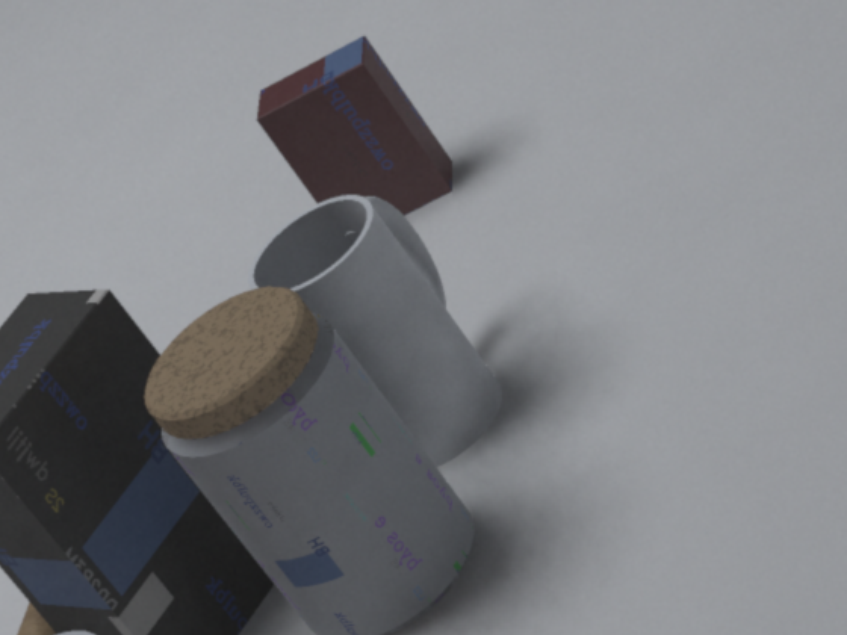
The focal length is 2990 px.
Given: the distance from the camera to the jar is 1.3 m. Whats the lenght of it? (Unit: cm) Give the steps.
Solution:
Distance ≈ 130.0 cm (as stated)
Opposite edges: (197, 317), (421, 615)
Span in pixels = √((421 - 197)² + (615 - 317)²) = 373 px
Physical span = distance · span in pixels / focal length = 130.0 · 373 / 2990 = 16.2 cm
